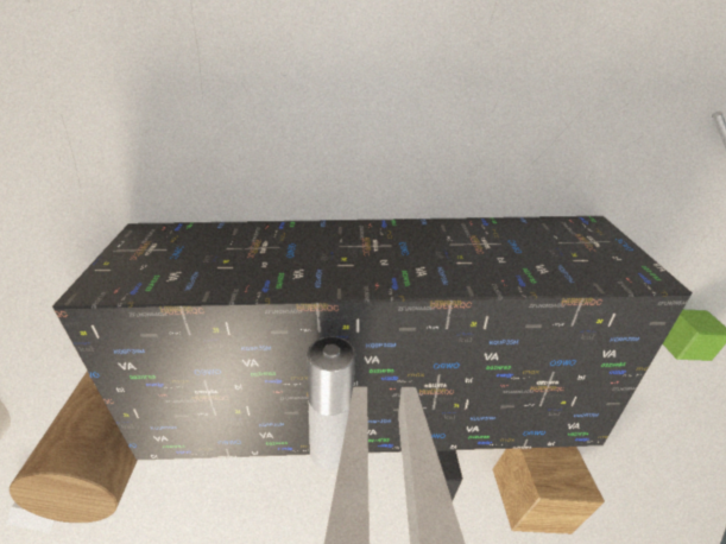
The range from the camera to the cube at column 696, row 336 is 23.3 cm.
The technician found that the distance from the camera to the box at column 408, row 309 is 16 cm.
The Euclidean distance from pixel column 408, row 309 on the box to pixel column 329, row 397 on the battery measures 4.6 cm.
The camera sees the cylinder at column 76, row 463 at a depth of 19.4 cm.
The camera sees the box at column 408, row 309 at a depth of 16 cm.
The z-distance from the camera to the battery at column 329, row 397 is 15.9 cm.
